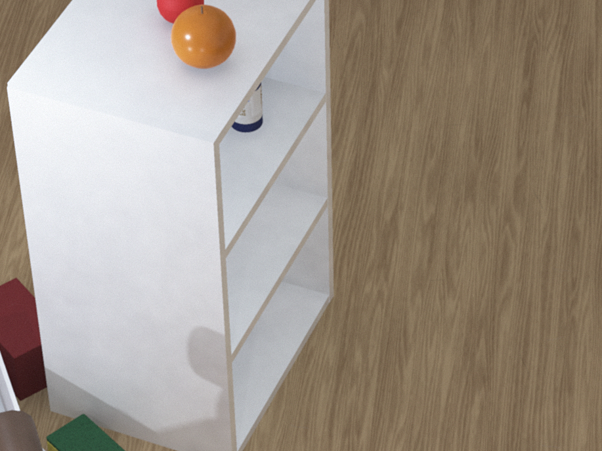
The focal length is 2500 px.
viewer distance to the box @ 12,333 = 351 cm
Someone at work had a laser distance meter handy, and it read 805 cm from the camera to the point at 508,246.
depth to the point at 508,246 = 805 cm
